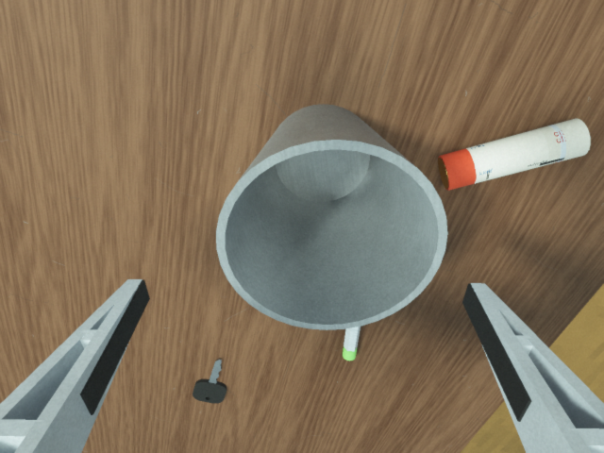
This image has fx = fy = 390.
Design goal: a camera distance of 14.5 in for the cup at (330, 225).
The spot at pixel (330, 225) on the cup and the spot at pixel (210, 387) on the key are 7.3 in apart.
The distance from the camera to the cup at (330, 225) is 7.8 in.
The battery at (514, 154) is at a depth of 7.2 in.
